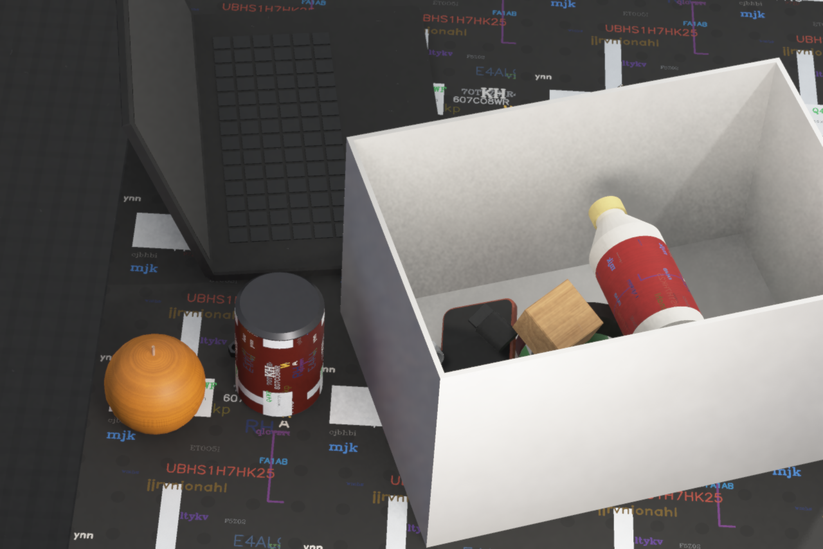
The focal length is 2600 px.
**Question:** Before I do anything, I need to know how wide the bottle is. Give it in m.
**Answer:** 0.06

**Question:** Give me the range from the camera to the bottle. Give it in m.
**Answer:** 2.1

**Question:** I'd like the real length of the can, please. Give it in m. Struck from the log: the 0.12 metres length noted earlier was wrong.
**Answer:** 0.13

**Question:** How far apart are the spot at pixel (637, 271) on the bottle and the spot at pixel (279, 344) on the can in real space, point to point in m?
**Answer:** 0.3

